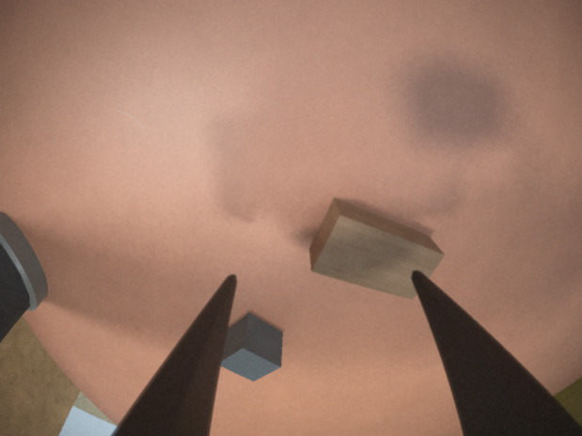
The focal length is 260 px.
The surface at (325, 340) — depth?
About 5.9 inches.
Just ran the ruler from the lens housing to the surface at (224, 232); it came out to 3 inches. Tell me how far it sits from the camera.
3 inches.
